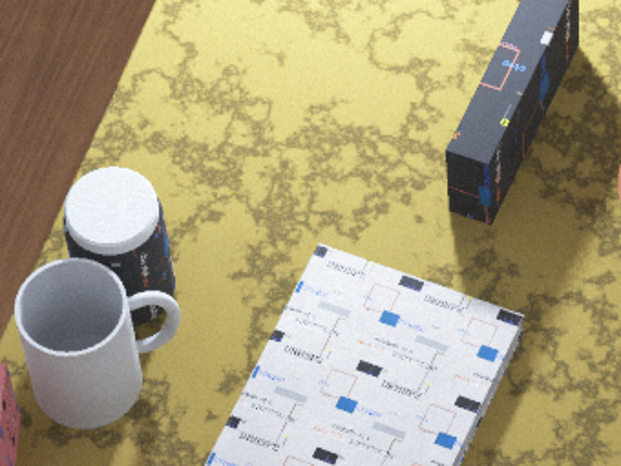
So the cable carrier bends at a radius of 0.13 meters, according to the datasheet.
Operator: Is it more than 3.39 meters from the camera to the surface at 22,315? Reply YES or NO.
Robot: NO
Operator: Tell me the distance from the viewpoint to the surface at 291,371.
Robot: 2.84 meters
